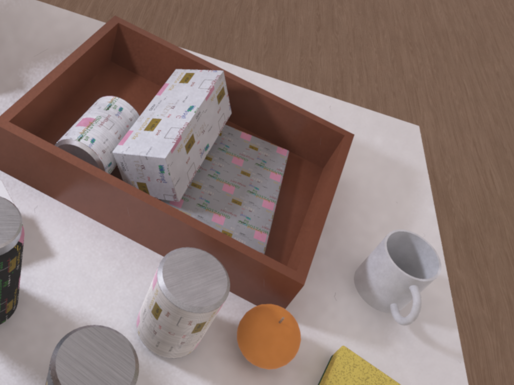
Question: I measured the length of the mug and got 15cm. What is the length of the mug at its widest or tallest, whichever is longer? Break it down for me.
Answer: Real span ~ 15.0 cm (as stated)
Answer: 15.0 cm
